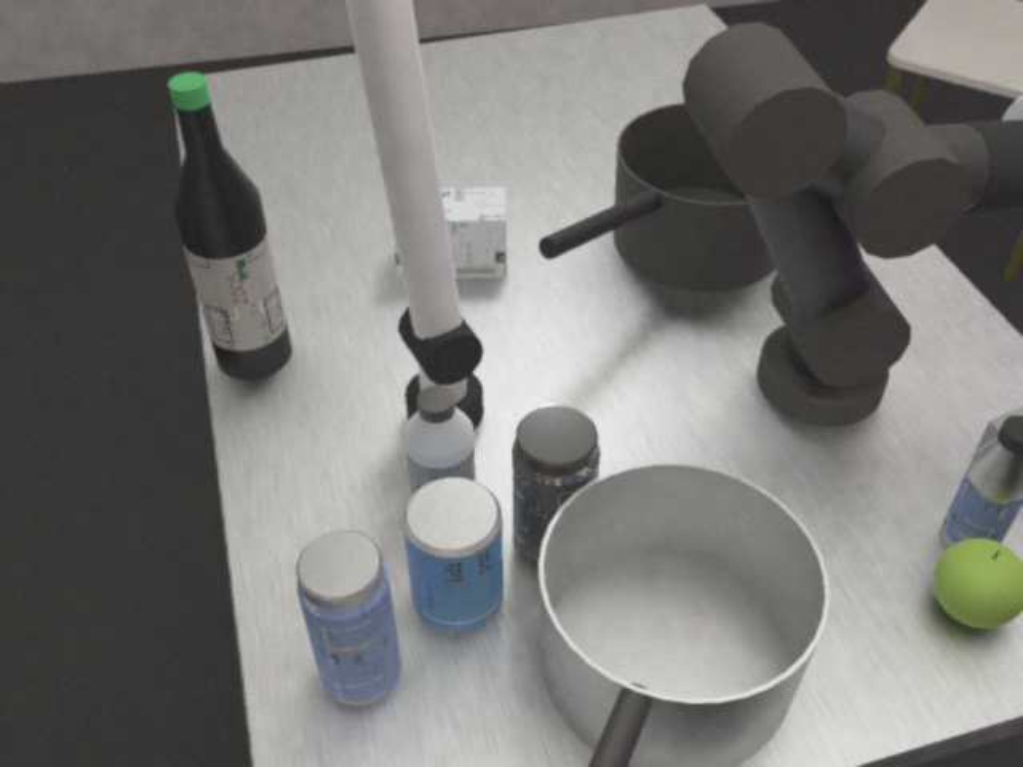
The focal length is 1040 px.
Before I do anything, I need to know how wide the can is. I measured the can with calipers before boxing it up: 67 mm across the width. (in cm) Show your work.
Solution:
True size ≈ 6.7 cm (from the question)
No estimate is needed, so the answer is 6.7 cm.
